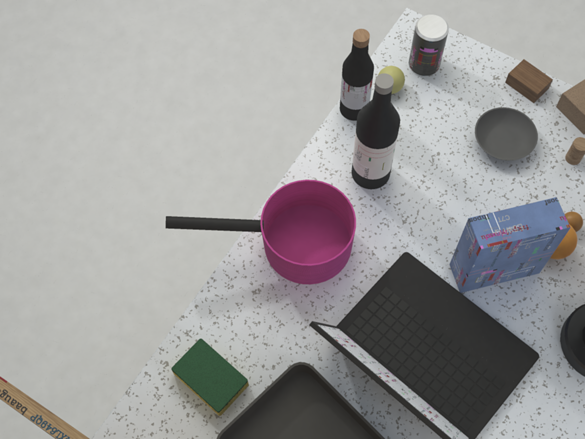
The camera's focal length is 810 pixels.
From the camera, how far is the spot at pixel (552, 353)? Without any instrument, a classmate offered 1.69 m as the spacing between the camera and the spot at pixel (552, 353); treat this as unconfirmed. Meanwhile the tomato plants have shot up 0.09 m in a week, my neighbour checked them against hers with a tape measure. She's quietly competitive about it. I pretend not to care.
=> 1.42 m
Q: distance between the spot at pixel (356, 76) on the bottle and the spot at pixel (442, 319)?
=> 0.47 m
